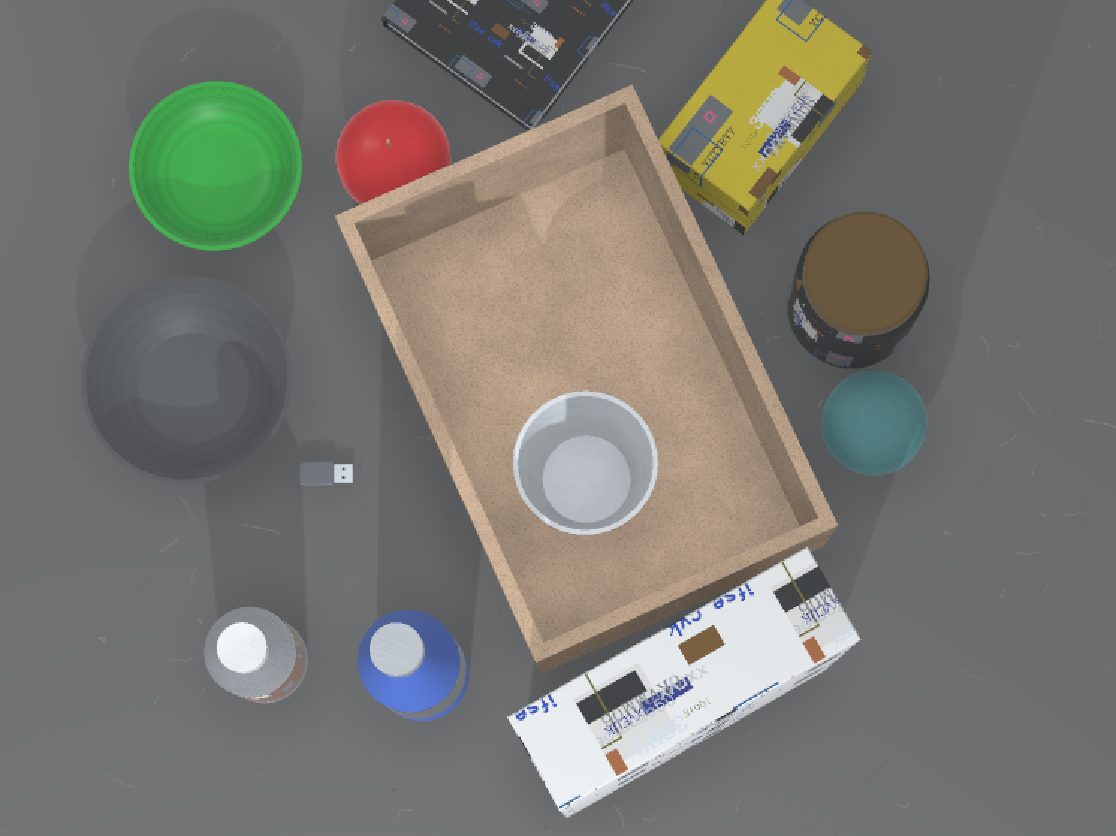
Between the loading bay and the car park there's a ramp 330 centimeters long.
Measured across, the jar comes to 8 centimeters.
